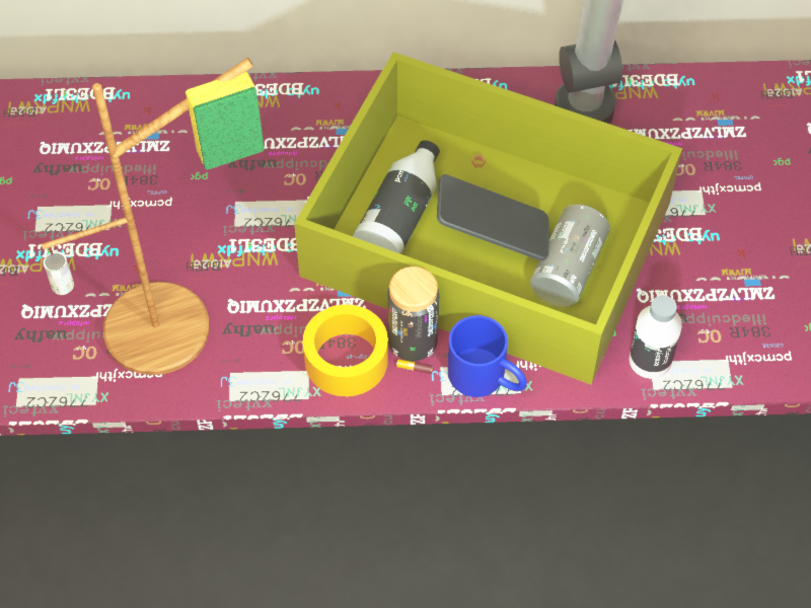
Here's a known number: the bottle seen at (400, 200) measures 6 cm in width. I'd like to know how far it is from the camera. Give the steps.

Real size = 6.0 cm (from the question)
Edges: (382, 183), (424, 206)
Apparent size = √((424 − 382)² + (206 − 183)²) = 48 px
Focal length ≈ 1650 px
Distance = focal length × real size ÷ apparent size = 1650 × 6.0 ÷ 48 = 206.2 cm
